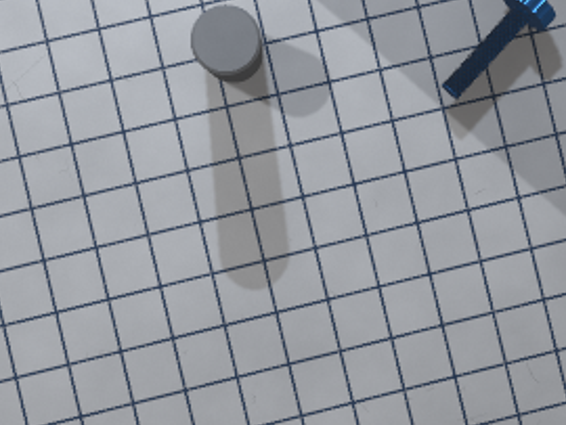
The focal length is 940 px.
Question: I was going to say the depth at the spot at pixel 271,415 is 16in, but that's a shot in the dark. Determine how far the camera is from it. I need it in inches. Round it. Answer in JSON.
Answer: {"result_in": 17}

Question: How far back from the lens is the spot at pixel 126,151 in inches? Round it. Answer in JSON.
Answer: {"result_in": 16}

